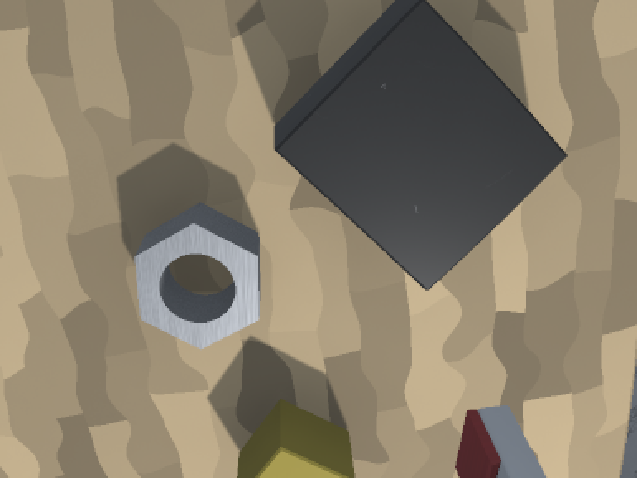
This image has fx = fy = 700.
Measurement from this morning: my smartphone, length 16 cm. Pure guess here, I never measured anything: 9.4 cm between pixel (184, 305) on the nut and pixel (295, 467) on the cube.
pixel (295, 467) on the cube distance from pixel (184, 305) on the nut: 6.8 cm
